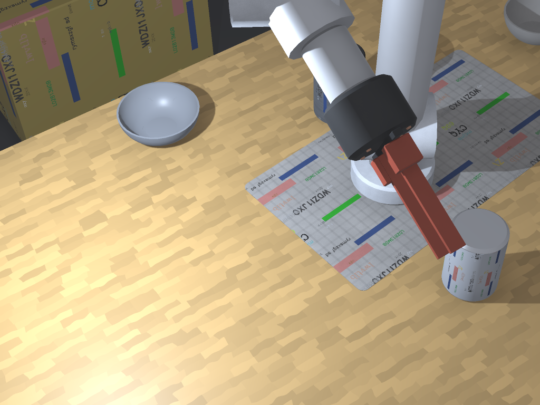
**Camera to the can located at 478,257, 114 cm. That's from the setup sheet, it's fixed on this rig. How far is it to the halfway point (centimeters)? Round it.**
57 cm

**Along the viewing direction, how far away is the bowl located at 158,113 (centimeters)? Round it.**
147 cm

